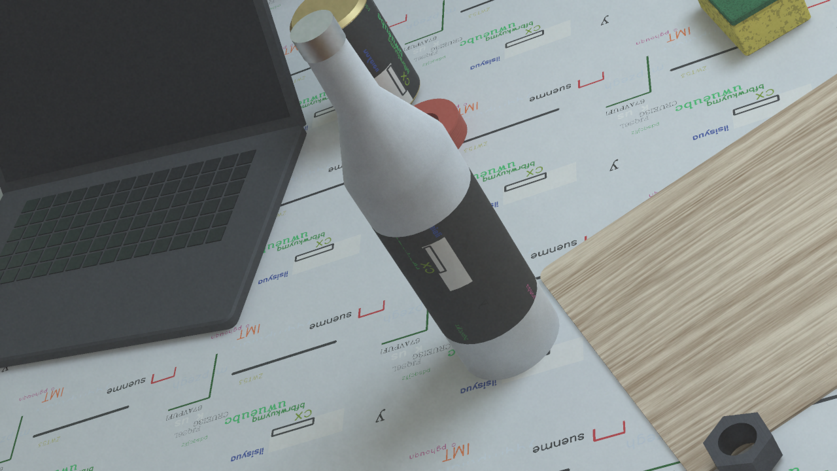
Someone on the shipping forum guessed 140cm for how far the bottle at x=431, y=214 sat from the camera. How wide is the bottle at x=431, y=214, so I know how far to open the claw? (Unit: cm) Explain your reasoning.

Distance ≈ 114.7 cm
Endpoints: (369, 224), (464, 161)
Size in the image = √((464 - 369)² + (224 - 161)²) = 114 px
Focal length ≈ 1760 px
Physical size = distance × size in the image / focal length = 114.7 × 114 / 1760 = 7.4 cm
